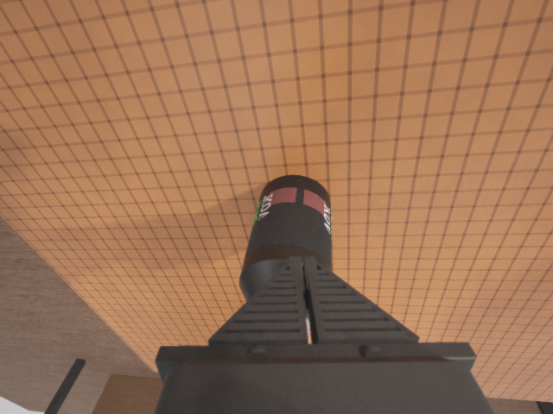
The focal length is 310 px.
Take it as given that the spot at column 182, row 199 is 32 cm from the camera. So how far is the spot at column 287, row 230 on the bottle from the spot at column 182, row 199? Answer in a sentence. In the real scene, the spot at column 287, row 230 on the bottle and the spot at column 182, row 199 are separated by 14.2 cm, point to point.
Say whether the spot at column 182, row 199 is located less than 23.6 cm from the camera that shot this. no
